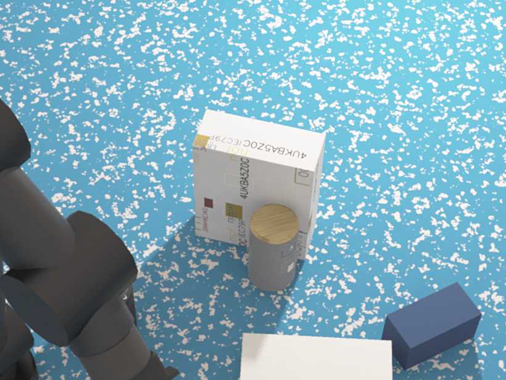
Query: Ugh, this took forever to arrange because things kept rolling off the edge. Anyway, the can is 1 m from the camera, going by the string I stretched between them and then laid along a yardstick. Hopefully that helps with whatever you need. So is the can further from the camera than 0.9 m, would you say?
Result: Yep.
